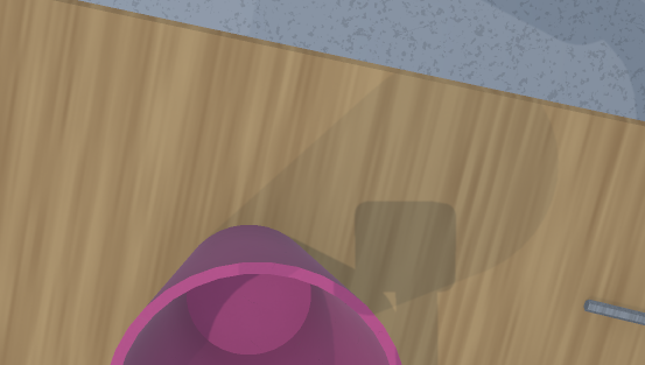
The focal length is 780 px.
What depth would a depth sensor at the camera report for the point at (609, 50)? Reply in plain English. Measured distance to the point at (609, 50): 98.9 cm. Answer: That's given as 98.9 cm.
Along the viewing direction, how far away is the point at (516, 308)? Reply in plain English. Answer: The depth is 32 cm.
